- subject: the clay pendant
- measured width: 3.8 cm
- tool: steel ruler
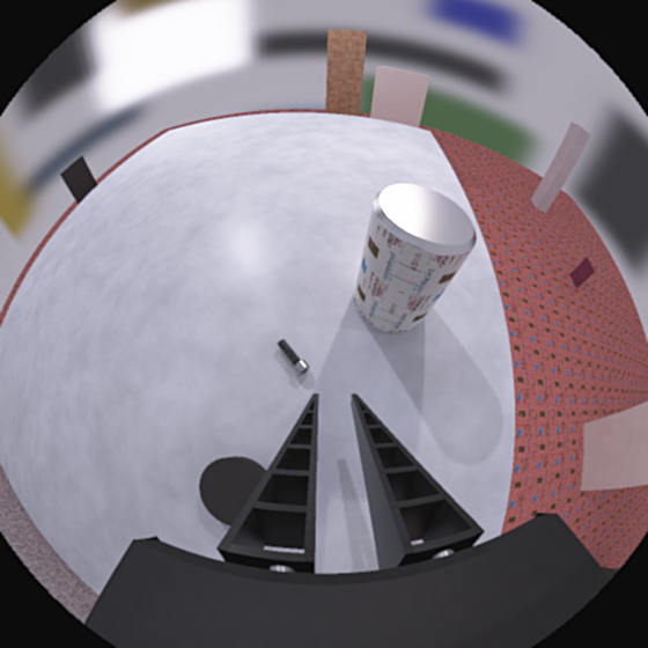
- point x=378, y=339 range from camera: 21 cm
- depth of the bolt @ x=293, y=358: 19 cm
